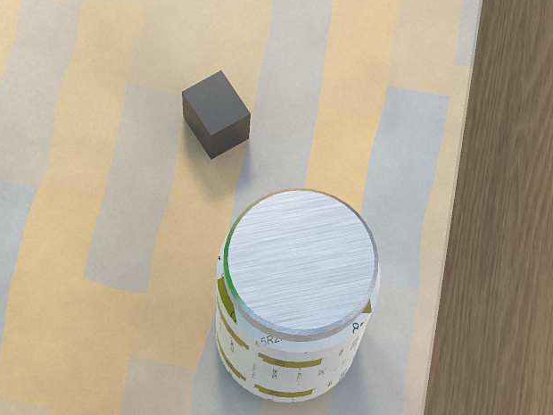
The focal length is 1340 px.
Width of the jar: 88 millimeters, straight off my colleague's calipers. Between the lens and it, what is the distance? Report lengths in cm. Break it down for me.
Actual span ≈ 8.8 cm (given)
Endpoints: (216, 295), (377, 295)
Span in pixels = 377 − 216 = 161 px
Distance = focal length × actual span / span in pixels = 1340 × 8.8 / 161 = 73.2 cm
